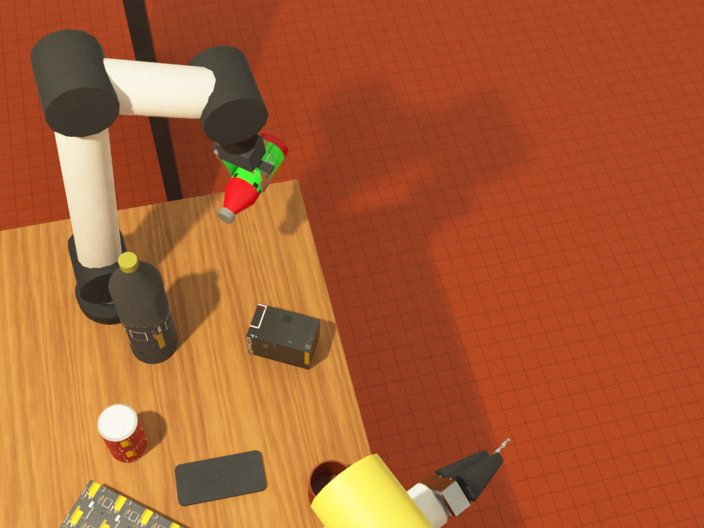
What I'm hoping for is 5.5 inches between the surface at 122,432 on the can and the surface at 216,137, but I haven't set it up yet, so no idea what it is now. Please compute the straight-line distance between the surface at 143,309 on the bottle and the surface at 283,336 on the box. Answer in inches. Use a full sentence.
Measured in 3D, the distance from the surface at 143,309 on the bottle to the surface at 283,336 on the box is 10.6 inches.

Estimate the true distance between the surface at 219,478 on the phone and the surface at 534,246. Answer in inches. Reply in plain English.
Straight-line distance, the surface at 219,478 on the phone to the surface at 534,246: 63.6 inches.

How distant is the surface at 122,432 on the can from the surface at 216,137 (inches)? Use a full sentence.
The straight-line distance between the surface at 122,432 on the can and the surface at 216,137 is 20.4 inches.

